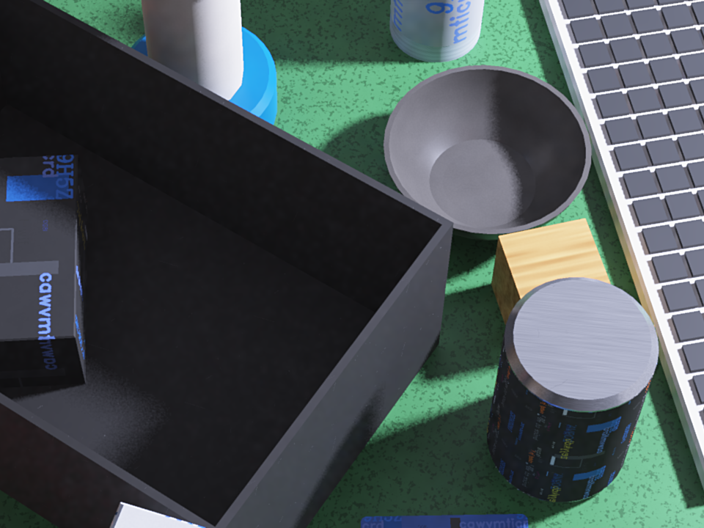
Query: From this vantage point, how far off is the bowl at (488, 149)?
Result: roughly 1054 mm
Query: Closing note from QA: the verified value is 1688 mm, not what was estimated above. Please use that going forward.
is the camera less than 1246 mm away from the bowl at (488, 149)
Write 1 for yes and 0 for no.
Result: 0
